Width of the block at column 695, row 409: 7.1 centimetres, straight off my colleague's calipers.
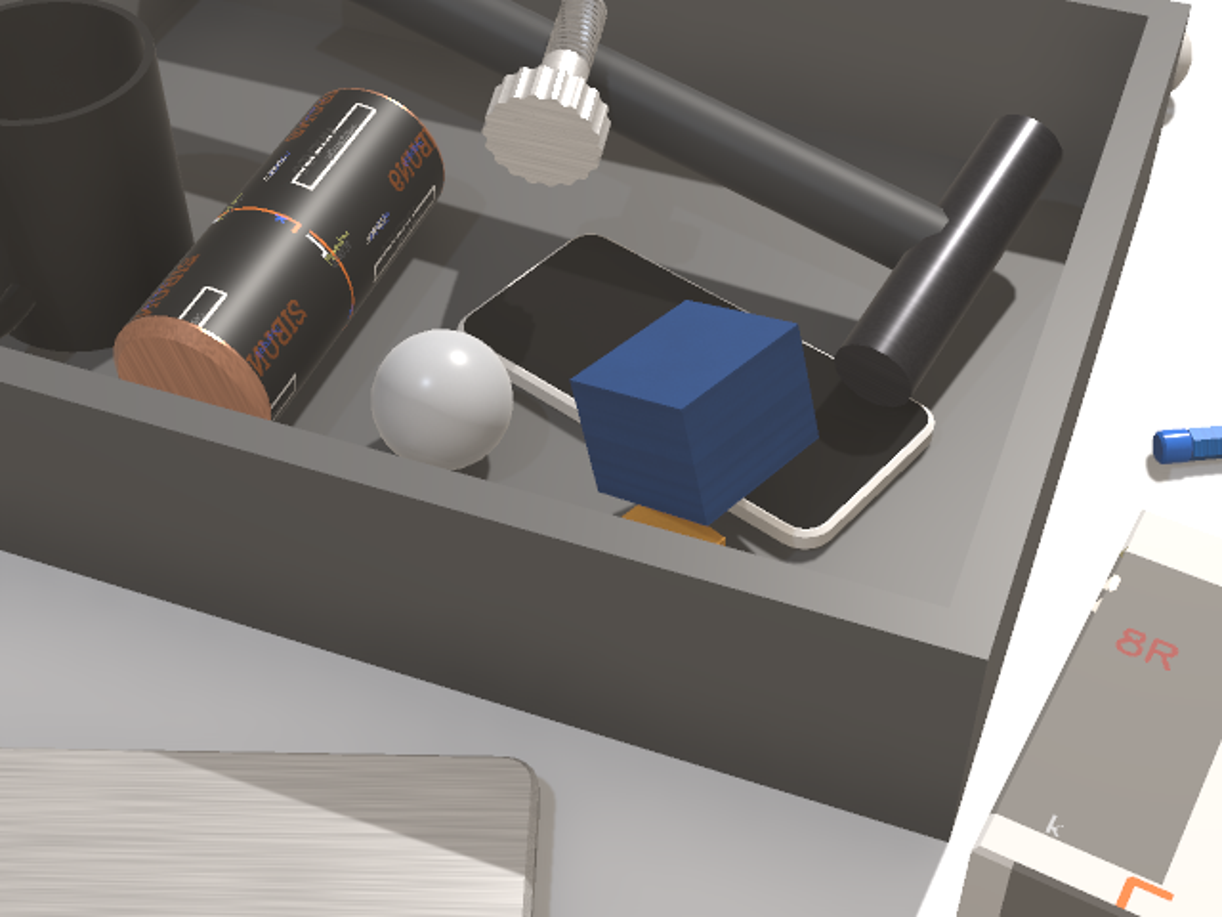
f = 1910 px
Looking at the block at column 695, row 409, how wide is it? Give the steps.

Real span = 7.1 cm (given)
Answer: 7.1 cm
